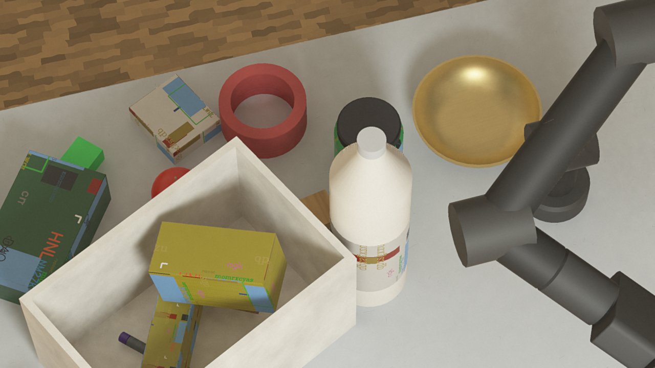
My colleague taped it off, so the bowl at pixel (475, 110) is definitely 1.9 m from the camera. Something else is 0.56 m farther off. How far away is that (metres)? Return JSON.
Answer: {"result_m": 2.46}
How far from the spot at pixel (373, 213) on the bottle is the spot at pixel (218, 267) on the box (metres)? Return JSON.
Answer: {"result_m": 0.14}
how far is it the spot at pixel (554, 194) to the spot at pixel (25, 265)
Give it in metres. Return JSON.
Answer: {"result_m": 0.47}
